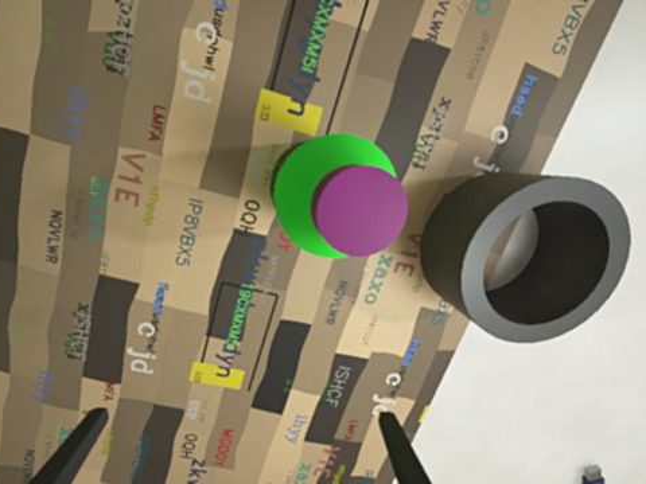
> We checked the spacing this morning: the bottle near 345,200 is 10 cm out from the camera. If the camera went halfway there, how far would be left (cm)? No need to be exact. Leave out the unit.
5
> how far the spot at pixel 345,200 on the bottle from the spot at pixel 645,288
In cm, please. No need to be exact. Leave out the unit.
30
